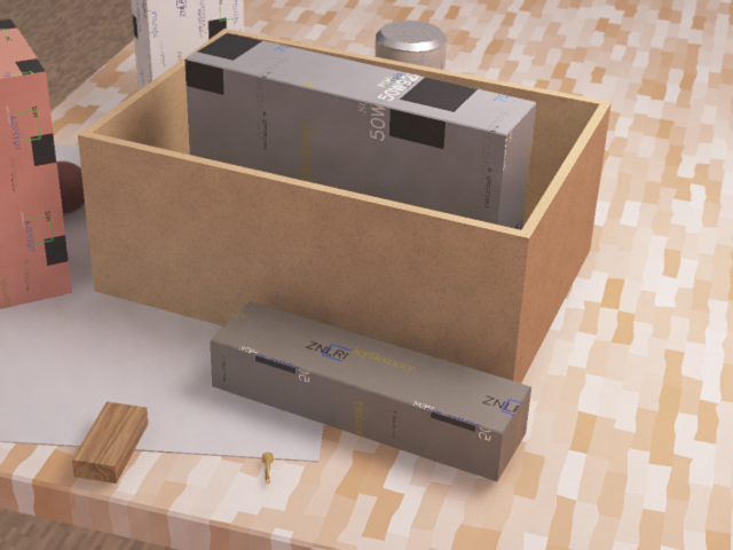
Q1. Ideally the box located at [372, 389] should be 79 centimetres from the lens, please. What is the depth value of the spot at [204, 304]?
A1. 84.2 centimetres

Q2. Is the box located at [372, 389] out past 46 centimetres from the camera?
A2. Yes

